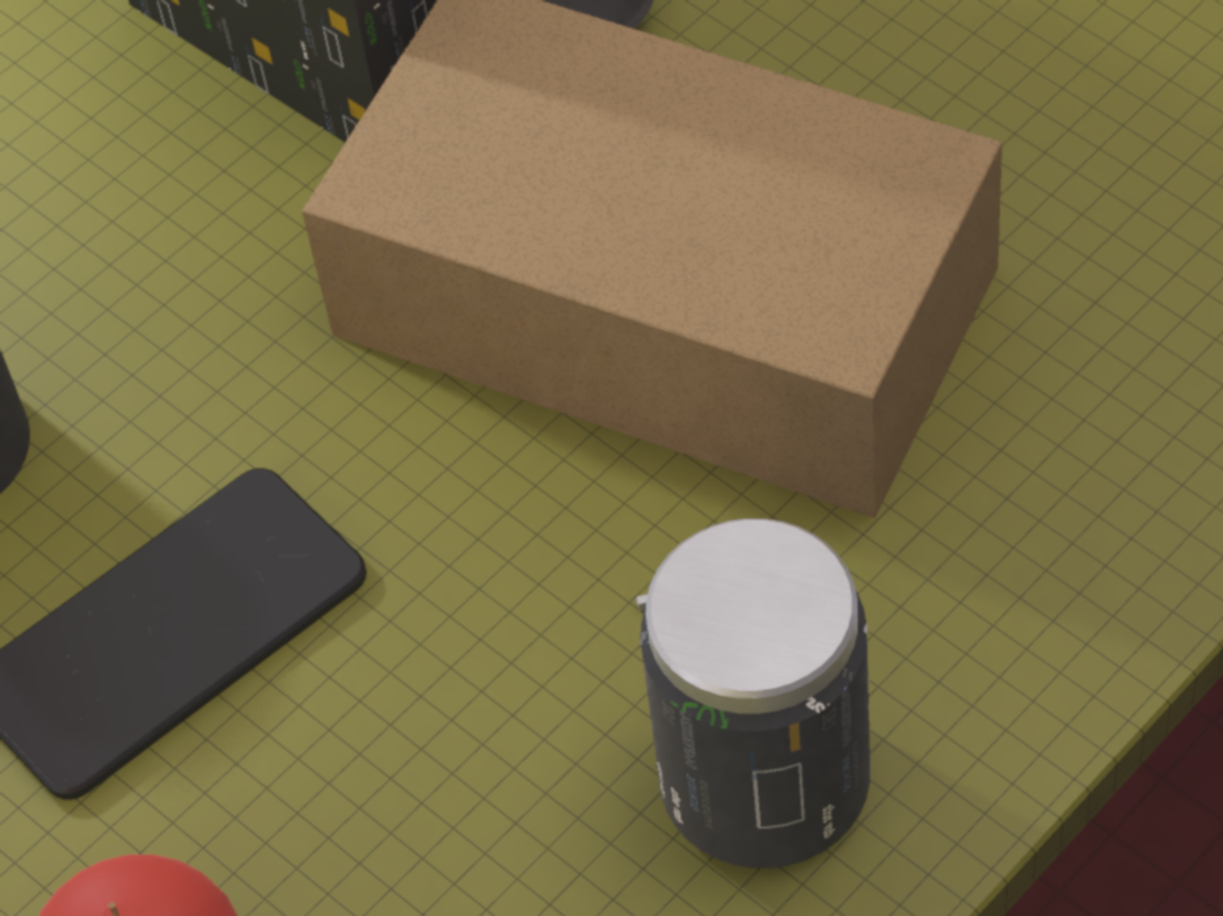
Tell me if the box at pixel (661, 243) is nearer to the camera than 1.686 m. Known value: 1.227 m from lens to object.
Yes.
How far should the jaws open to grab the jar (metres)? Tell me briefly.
0.074 m wide.
